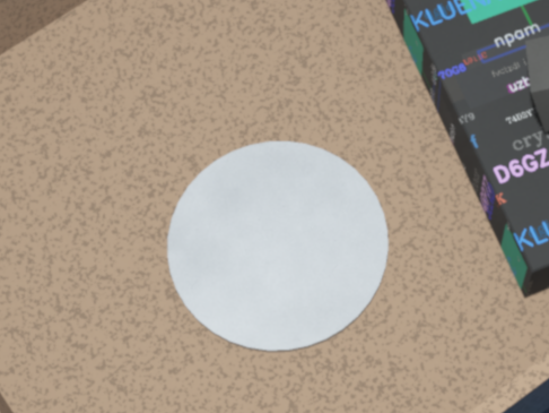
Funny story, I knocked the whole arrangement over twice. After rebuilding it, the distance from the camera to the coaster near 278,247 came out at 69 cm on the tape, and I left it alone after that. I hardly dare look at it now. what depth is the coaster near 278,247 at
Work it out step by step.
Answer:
Depth = 69.0 cm, as given
So the depth is 69.0 cm.
